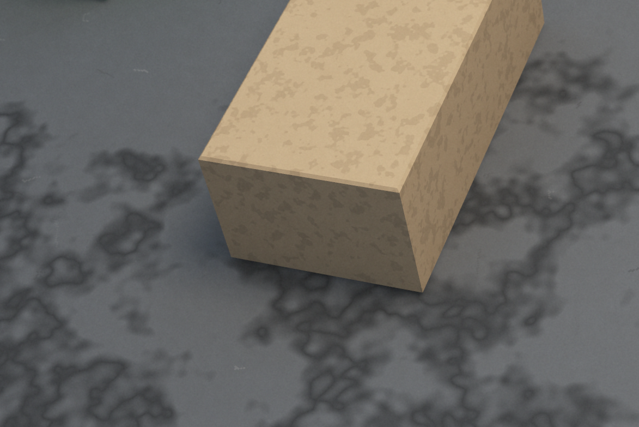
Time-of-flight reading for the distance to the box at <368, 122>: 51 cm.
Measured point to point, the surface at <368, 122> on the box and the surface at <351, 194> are 2 cm apart.
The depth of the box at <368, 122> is 51 cm.
